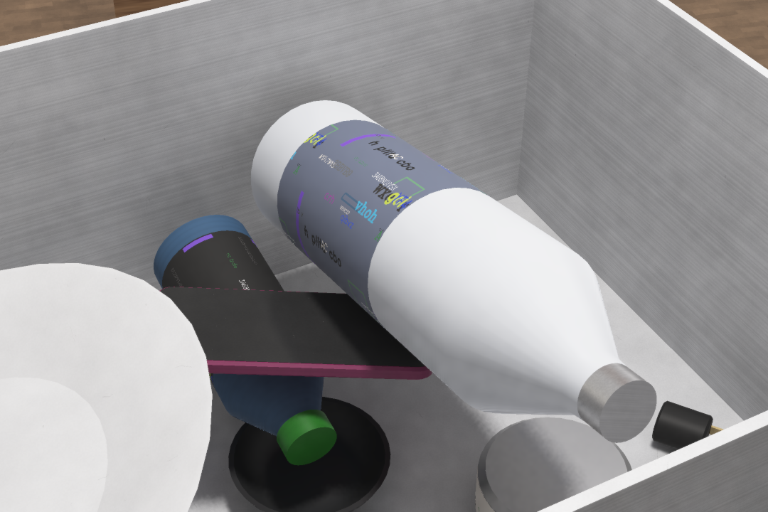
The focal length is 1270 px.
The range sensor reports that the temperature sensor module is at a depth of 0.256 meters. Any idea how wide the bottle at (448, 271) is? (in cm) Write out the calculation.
Depth ≈ 61.9 cm
Edge pixels: (409, 350), (504, 207)
Span in pixels = √((504 - 409)² + (350 - 207)²) = 172 px
True span = depth × span in pixels / focal length = 61.9 × 172 / 1270 = 8.4 cm
